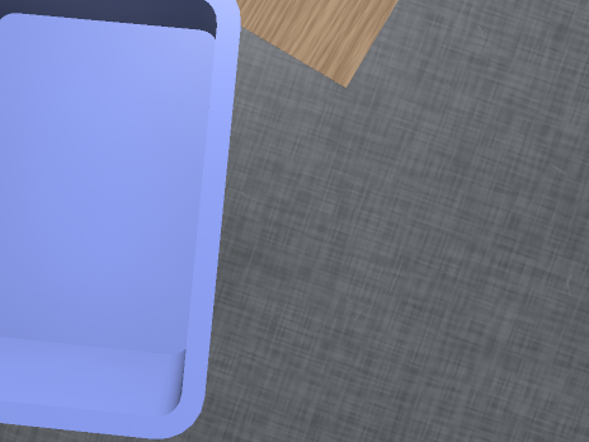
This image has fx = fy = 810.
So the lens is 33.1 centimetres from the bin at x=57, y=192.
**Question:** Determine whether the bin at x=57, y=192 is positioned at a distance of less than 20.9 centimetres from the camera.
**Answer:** No

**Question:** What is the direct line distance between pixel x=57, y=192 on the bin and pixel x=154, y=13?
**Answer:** Measured in 3D, the distance from pixel x=57, y=192 on the bin to pixel x=154, y=13 is 8.9 centimetres.

